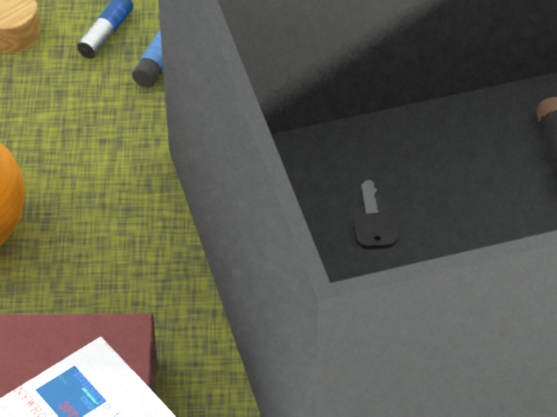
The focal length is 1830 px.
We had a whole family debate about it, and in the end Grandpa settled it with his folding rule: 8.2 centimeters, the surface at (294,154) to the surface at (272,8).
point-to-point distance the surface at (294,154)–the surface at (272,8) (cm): 8.2
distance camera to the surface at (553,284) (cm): 61.9
